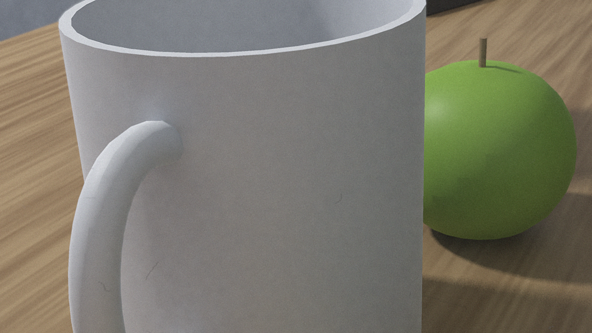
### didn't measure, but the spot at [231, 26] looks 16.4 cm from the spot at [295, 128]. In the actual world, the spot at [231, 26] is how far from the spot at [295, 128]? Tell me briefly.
They're about 8.9 cm apart.

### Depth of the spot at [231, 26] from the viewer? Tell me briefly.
It's roughly 26 cm from the lens.

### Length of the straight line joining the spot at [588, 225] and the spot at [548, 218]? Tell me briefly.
My estimate is 1.5 cm.

